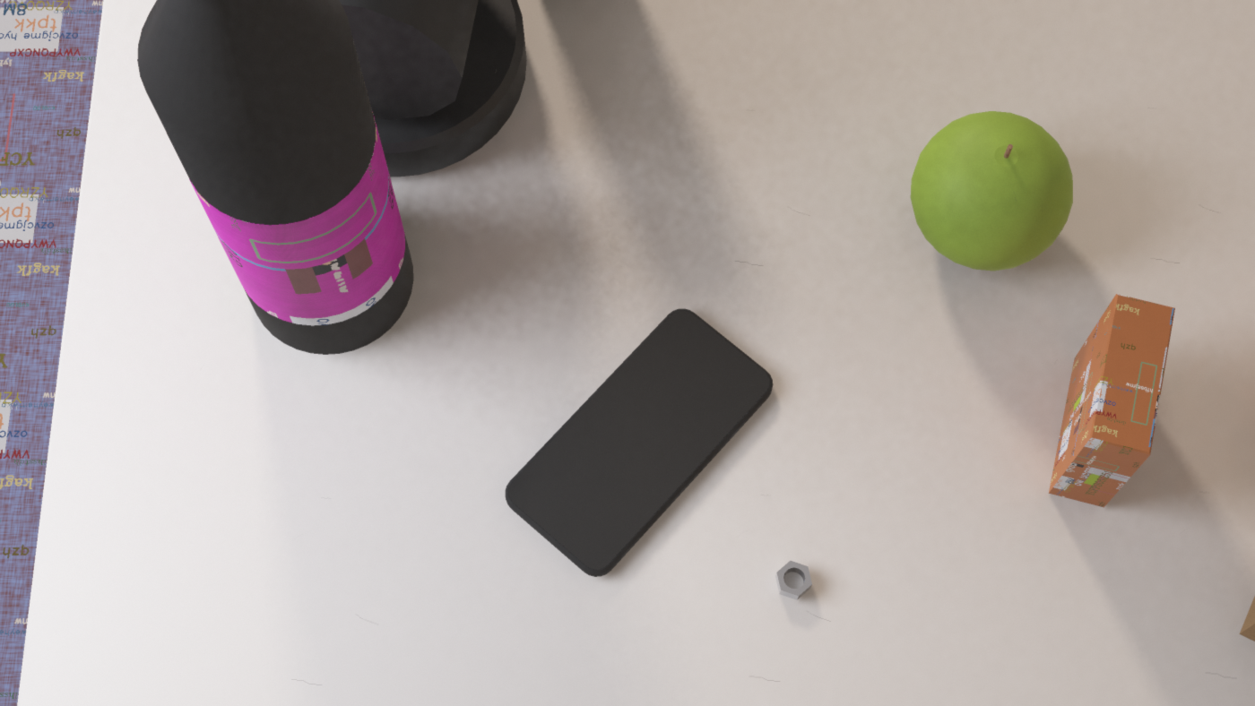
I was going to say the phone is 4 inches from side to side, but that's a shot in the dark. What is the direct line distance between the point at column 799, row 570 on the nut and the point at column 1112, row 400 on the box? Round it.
About 7 inches
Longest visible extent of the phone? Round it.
About 6 inches
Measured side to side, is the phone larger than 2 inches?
Yes
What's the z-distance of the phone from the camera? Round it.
About 35 inches
